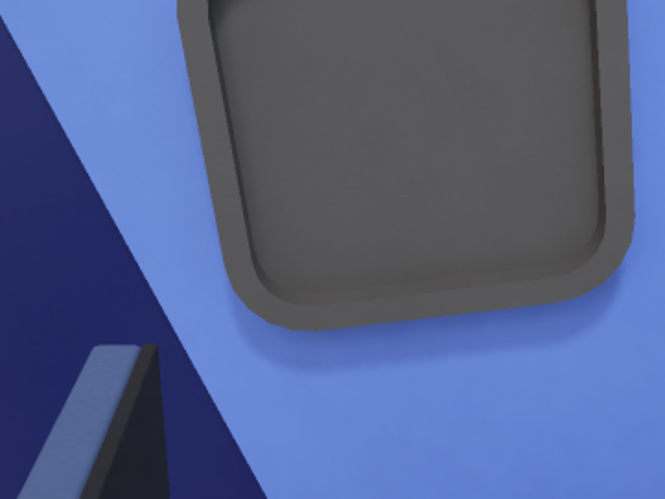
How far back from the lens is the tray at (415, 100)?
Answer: 0.235 metres
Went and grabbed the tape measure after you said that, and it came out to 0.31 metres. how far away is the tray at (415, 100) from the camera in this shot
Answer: 0.31 metres
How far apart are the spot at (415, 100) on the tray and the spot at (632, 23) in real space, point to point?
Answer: 0.07 metres
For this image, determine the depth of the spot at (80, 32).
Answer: 0.308 metres
